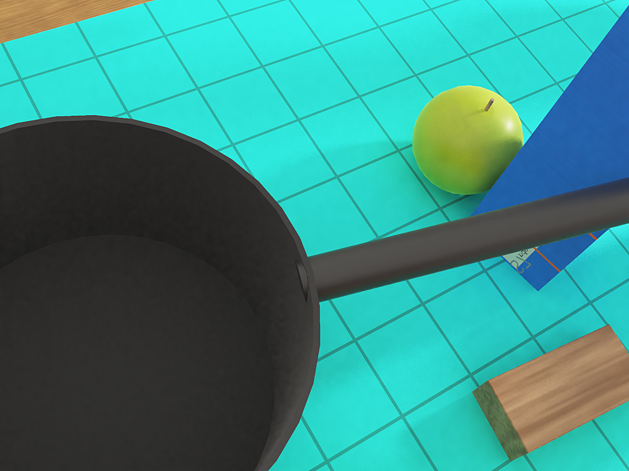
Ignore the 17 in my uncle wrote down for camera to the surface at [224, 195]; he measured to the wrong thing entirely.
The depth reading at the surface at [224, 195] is 14.2 in.
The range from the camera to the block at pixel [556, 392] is 16.1 in.
